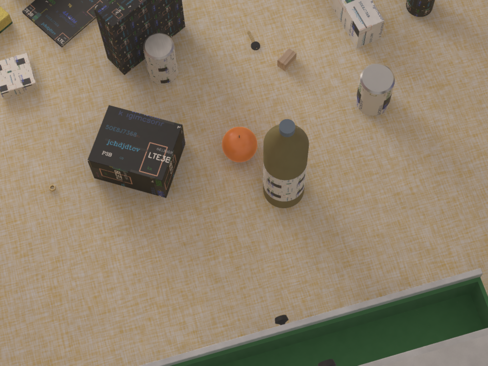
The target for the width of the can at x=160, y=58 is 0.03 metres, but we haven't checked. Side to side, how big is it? 0.06 metres.
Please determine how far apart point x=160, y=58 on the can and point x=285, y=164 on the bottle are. 0.41 metres.
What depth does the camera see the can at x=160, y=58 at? 2.18 metres.
